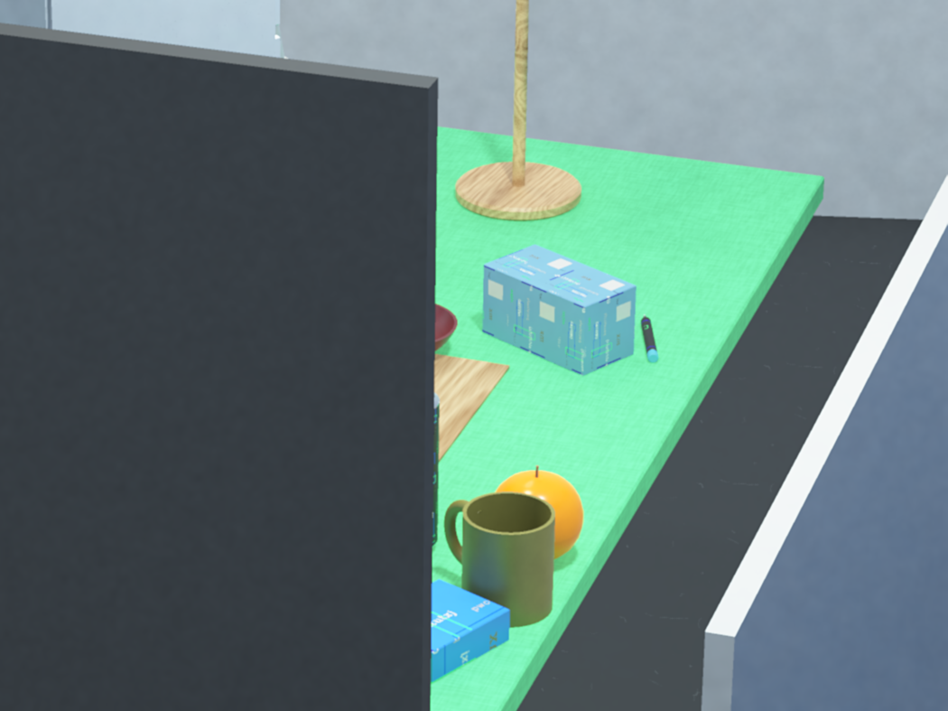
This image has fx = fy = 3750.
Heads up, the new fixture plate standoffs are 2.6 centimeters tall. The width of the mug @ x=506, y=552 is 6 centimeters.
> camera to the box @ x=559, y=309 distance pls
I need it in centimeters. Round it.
261
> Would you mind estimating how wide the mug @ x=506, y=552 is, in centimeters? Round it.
6
